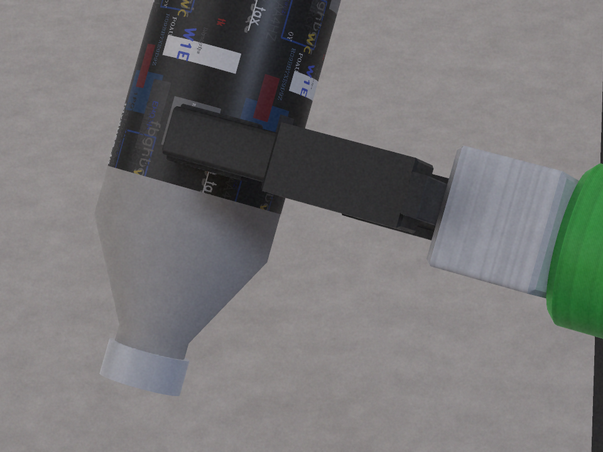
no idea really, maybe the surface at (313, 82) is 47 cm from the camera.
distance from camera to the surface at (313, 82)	70 cm
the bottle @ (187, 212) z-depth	68 cm
